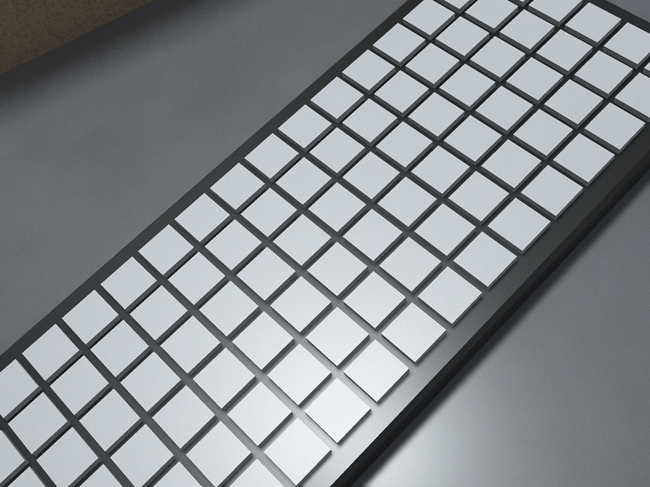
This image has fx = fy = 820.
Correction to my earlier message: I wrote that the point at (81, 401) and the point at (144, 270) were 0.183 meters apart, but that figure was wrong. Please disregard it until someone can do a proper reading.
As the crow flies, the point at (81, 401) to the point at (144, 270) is 0.054 meters.
